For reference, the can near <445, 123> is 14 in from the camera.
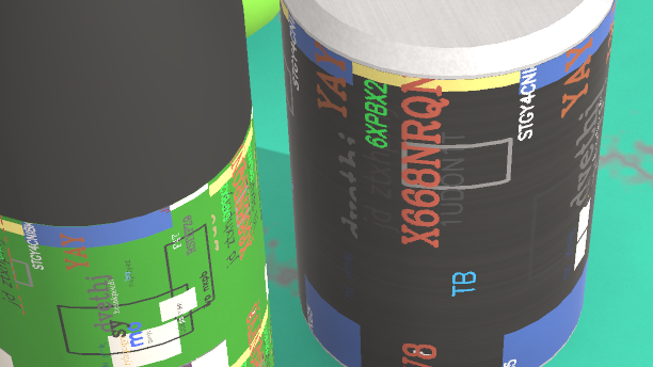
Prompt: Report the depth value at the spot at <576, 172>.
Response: Approx. 15.2 in

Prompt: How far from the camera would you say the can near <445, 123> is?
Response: 14 in

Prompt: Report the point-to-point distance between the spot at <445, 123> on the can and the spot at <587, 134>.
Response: Approx. 1.7 in

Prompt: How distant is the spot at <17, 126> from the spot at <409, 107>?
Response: Approx. 3.8 in

